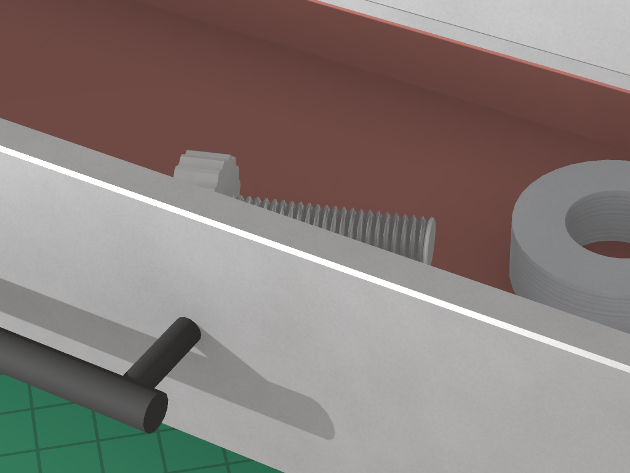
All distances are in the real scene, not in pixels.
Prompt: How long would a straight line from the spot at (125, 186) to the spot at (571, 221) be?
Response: 152 mm

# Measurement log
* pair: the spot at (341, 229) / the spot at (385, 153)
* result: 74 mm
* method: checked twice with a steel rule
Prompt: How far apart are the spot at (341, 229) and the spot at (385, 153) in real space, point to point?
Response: 74 mm

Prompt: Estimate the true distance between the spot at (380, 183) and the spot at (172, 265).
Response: 136 mm

